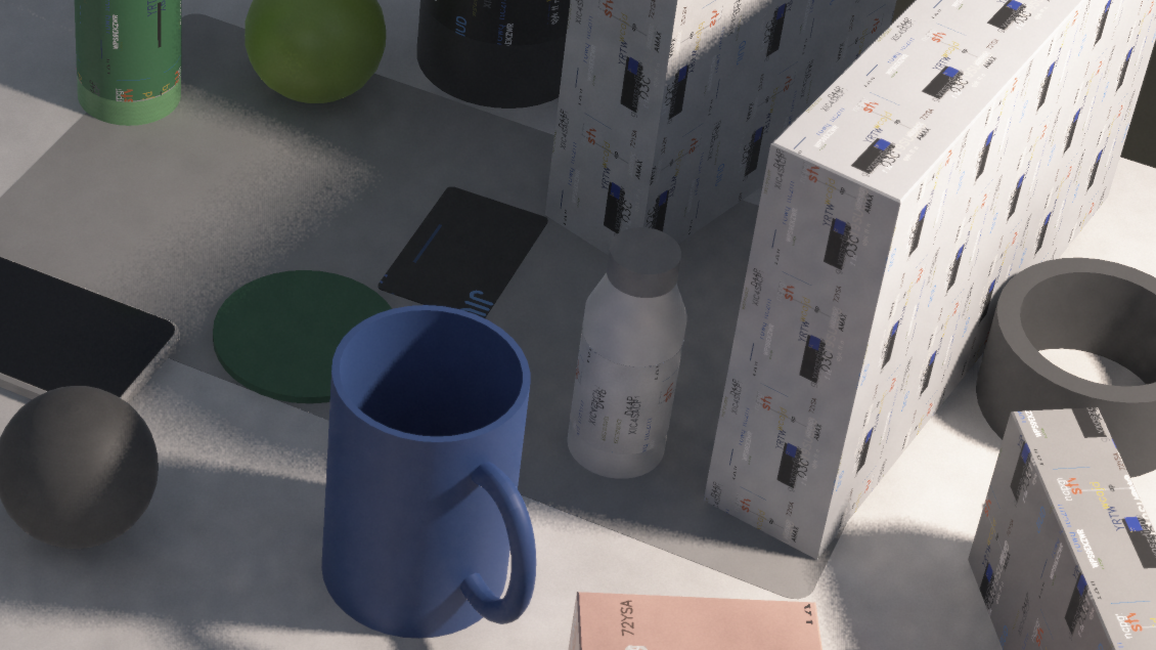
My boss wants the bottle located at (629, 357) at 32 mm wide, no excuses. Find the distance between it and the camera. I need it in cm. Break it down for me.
True size ≈ 4.2 cm
Edge pixels: (580, 345), (679, 360)
Size in pixels = √((679 - 580)² + (360 - 345)²) = 100 px
Focal length ≈ 2570 px
Distance from the camera = focal length · true size / size in pixels = 2570 · 4.2 / 100 = 107.9 cm
